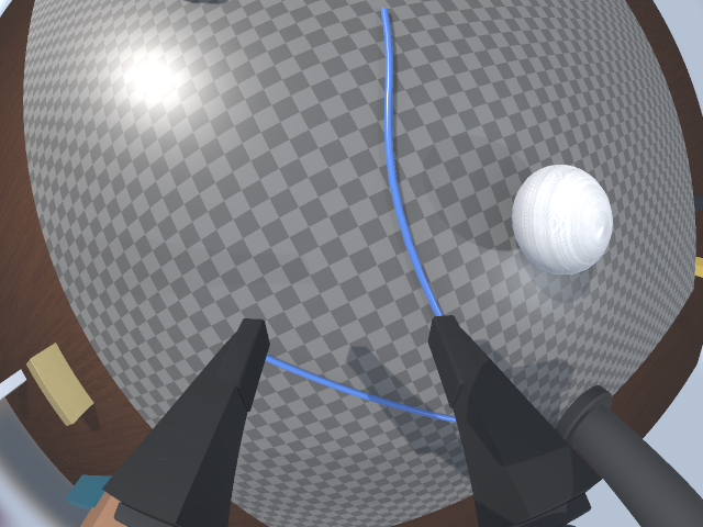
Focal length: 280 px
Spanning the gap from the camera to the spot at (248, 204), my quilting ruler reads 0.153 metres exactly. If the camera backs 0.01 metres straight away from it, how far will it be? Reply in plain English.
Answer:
Going by the figure you gave, it's 0.163 metres.
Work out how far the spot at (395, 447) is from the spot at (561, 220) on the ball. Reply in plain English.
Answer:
0.21 metres
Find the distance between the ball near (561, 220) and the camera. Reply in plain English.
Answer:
It's 0.109 metres away.
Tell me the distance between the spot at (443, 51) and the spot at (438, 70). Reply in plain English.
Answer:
Straight line: 0.018 metres.
